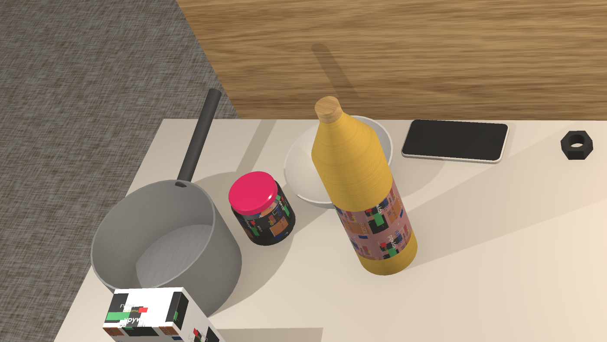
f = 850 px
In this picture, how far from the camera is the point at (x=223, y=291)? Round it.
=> The point at (x=223, y=291) sits about 127 centimeters away.
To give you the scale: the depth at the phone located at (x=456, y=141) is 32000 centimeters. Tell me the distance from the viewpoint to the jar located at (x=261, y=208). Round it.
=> Around 125 centimeters.
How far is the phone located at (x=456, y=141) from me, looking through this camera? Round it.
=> It looks closer to 133 centimeters, so I'd double-check that 32000 centimeters.
